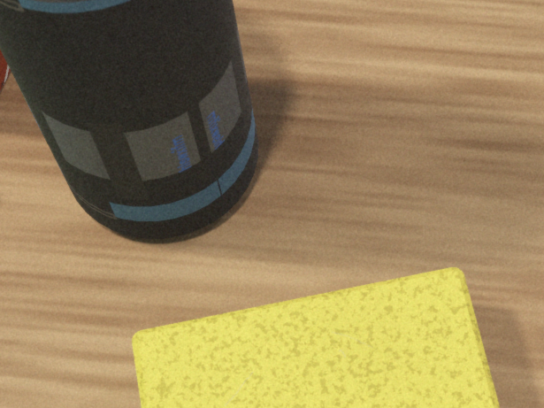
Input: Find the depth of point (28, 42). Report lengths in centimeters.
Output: 30.7cm
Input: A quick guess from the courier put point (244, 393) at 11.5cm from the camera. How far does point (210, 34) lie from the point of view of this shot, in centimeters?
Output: 32.5cm
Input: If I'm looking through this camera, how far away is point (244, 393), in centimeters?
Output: 35.1cm
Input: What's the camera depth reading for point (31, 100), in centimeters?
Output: 34.4cm
